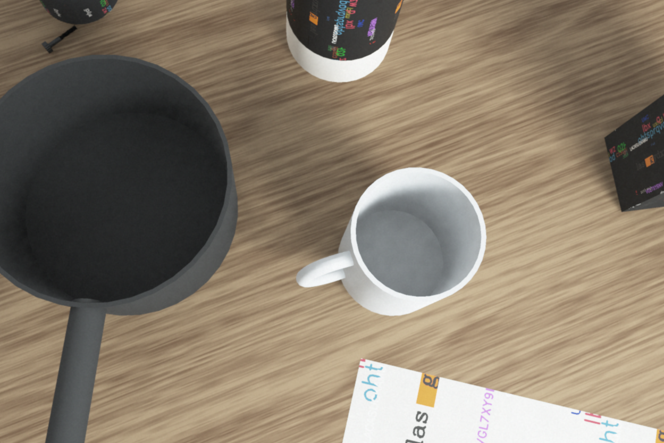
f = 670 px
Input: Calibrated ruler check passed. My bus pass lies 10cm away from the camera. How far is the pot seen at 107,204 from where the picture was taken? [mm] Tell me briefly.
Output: Roughly 524 millimetres.
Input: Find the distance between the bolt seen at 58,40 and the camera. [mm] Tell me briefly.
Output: 548 millimetres.
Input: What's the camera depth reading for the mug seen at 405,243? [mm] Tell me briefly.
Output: About 534 millimetres from the camera.
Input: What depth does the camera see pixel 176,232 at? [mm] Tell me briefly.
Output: 523 millimetres.
